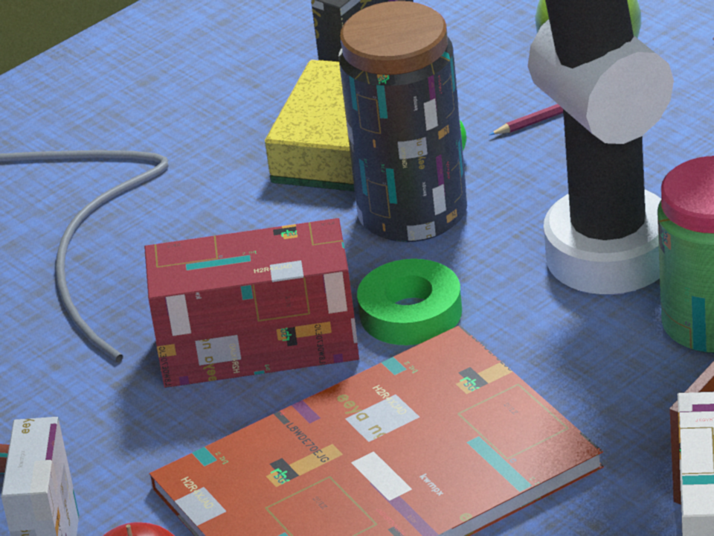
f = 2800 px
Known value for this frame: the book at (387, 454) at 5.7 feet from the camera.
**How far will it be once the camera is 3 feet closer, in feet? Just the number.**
2.7

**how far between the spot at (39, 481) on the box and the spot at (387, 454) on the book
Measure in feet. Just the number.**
0.7

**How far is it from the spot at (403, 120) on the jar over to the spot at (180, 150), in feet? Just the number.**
0.8

